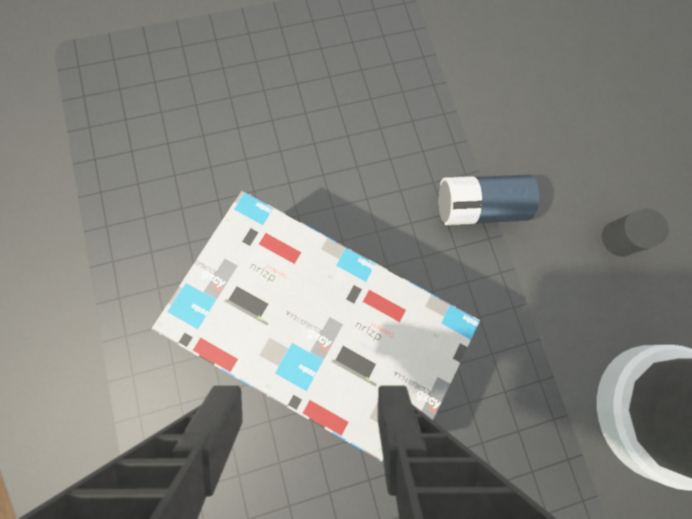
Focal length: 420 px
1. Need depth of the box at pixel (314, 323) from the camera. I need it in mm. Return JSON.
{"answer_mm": 220}
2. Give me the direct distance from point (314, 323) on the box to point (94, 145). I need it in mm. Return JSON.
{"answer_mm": 224}
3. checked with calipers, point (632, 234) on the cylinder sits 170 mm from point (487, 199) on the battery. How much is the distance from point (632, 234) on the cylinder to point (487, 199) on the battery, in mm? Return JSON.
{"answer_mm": 170}
